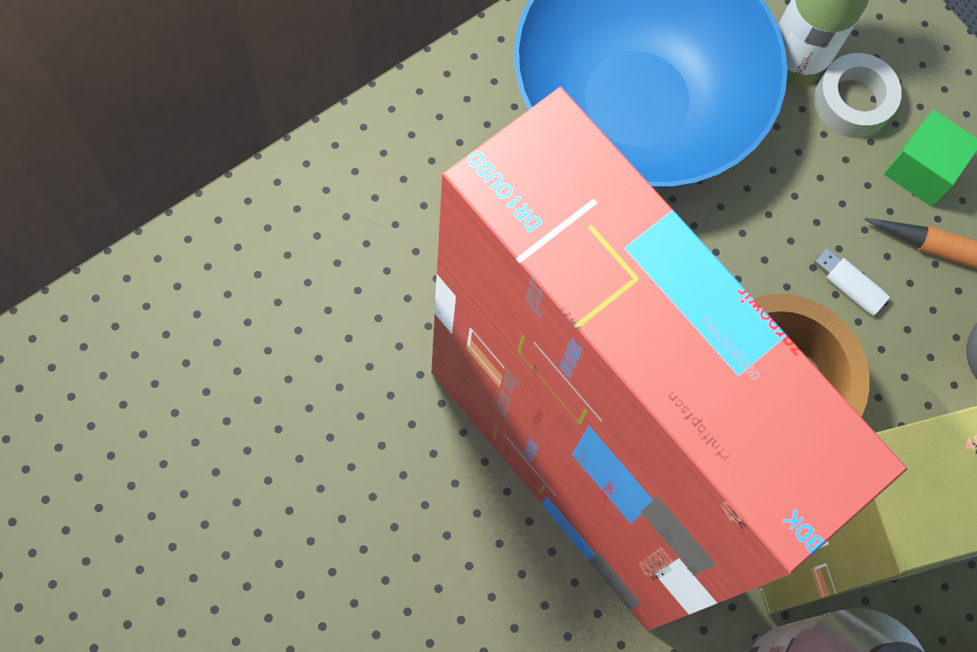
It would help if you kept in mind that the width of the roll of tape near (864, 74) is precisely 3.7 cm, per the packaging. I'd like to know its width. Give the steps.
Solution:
True span = 3.7 cm, as given
Answer: 3.7 cm
